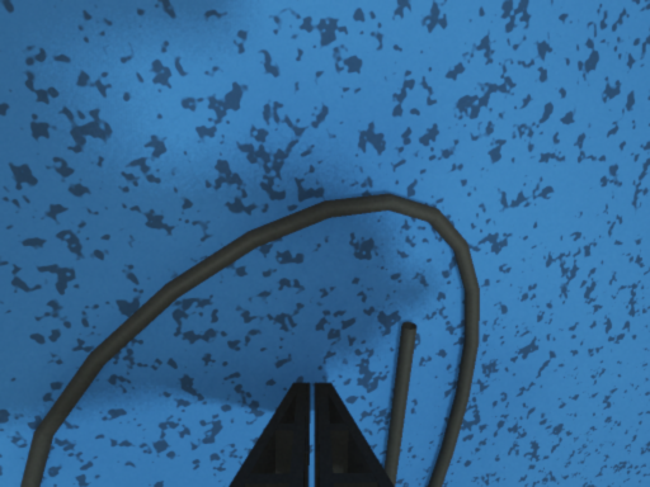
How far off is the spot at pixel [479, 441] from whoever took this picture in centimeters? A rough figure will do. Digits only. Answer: 15
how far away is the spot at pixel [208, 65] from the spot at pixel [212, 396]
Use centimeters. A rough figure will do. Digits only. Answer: 8
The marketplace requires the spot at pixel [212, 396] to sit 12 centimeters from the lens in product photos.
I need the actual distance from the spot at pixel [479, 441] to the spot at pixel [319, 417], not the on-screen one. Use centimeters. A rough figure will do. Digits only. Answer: 8
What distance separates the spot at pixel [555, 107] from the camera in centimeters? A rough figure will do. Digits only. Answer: 11
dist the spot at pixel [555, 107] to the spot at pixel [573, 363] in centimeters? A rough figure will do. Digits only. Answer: 9
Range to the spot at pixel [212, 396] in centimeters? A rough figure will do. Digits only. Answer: 11
